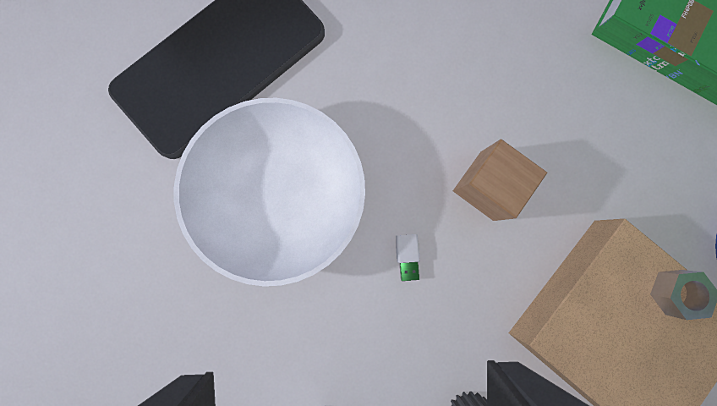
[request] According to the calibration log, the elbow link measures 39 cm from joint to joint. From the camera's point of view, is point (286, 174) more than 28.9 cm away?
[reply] No.
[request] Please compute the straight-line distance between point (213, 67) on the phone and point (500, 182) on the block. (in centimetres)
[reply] Approximately 20.1 cm.
